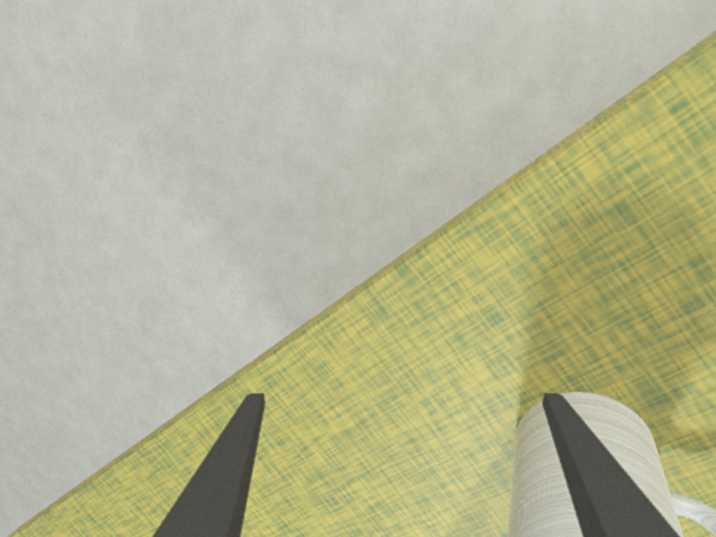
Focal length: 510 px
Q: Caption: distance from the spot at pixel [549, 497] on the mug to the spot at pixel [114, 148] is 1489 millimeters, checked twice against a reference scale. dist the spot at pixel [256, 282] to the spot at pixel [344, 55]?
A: About 644 millimeters
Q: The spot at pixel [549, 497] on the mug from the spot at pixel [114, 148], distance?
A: 1489 millimeters
